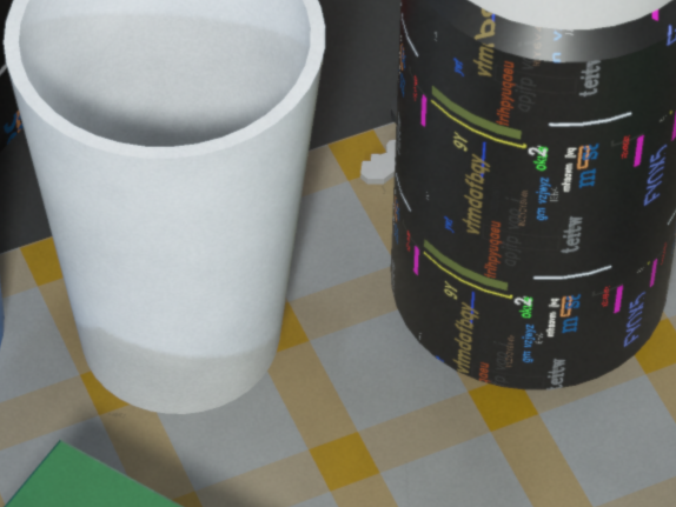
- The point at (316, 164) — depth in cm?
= 76.1
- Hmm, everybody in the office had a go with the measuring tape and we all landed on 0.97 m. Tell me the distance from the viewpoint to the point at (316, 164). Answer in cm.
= 97
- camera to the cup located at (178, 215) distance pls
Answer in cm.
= 81.8
